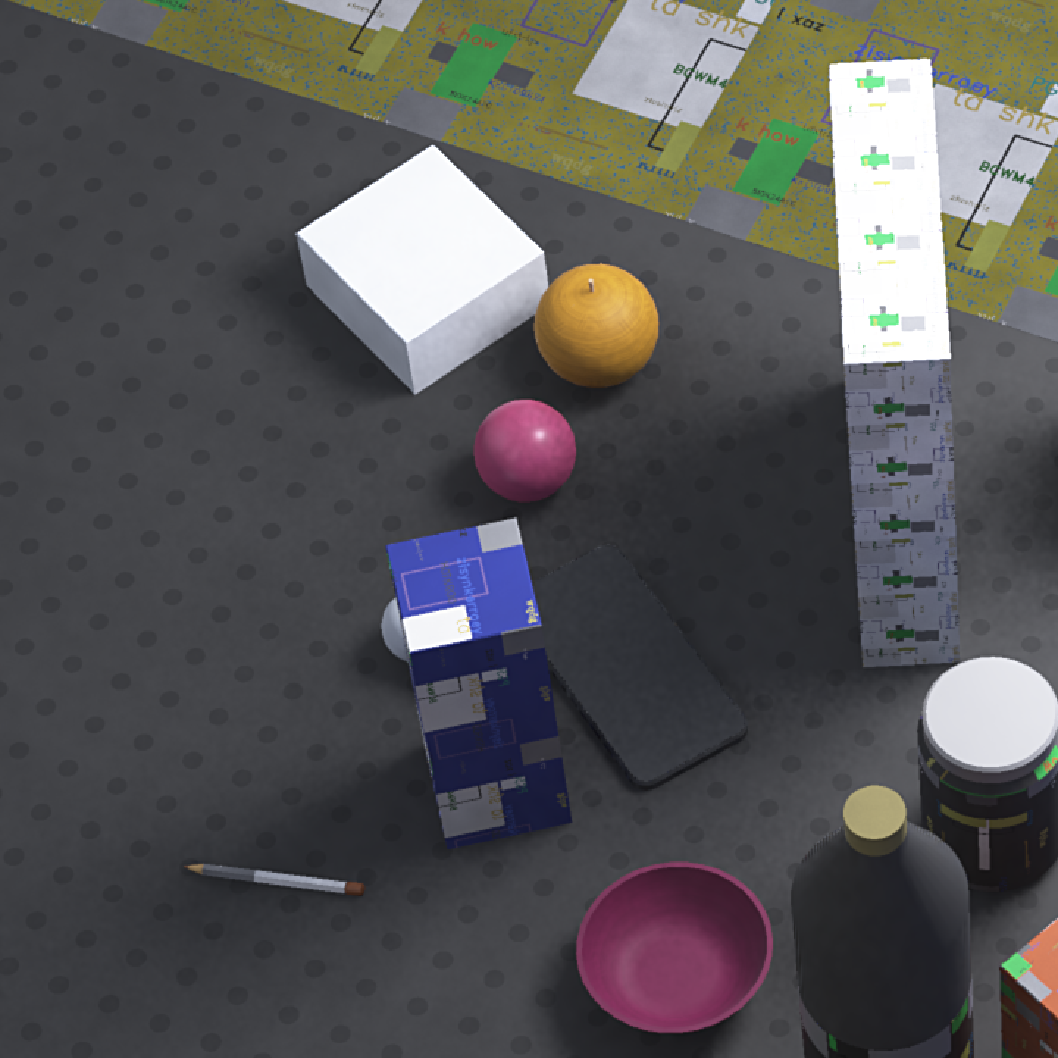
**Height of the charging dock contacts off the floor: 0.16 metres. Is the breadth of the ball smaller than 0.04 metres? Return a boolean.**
false

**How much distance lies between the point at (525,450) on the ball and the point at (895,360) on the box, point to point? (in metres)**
0.34 metres

